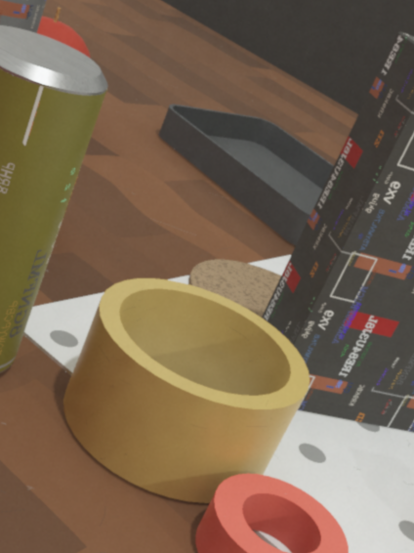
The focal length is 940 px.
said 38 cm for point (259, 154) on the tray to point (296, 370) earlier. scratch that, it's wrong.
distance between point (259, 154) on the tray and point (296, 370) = 46 cm.
